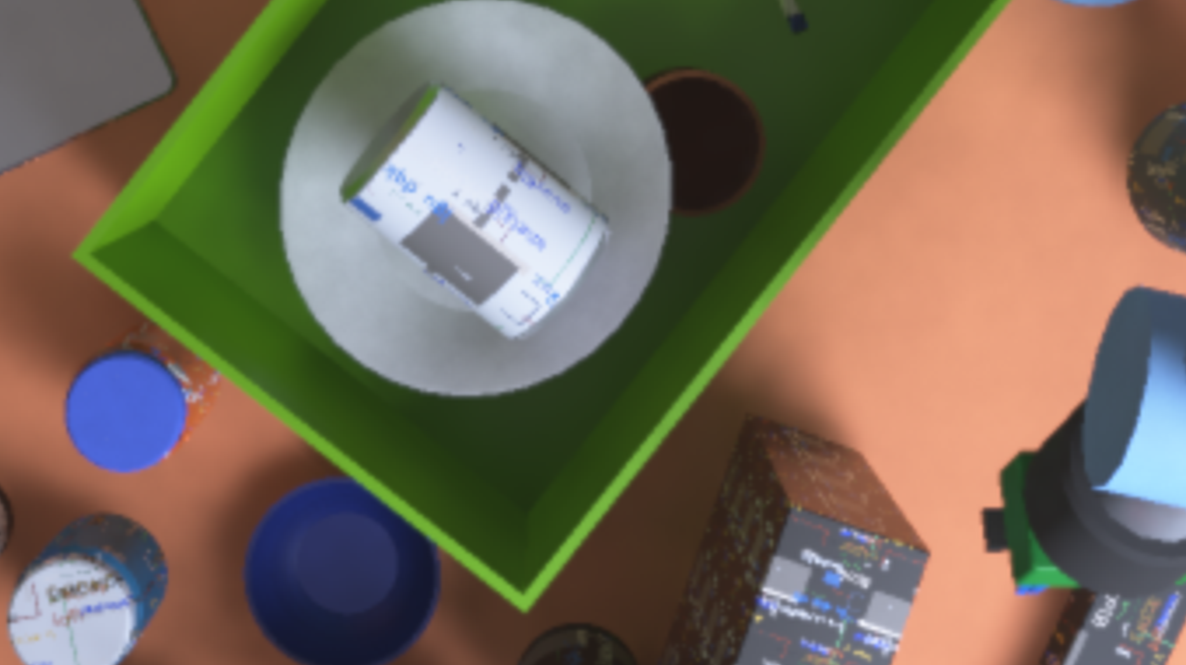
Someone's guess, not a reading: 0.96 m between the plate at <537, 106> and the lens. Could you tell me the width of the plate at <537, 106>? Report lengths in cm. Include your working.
Distance from the camera ≈ 110.6 cm
Endpoints: (334, 337), (613, 58)
Size in pixels = √((613 − 334)² + (337 − 58)²) = 395 px
Focal length ≈ 2260 px
Physical size = distance from the camera × size in pixels / focal length = 110.6 × 395 / 2260 = 19.3 cm
